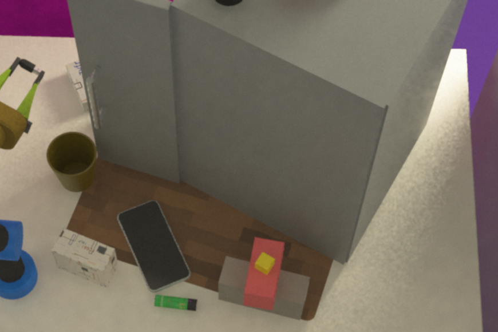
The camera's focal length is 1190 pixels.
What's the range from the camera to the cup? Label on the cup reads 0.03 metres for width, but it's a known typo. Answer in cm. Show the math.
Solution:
Real span ≈ 8.0 cm
Edge pixels: (47, 161), (95, 161)
Apparent span = 95 - 47 = 48 px
Distance from the camera = focal length · real span / apparent span = 1190 · 8.0 / 48 = 198.3 cm
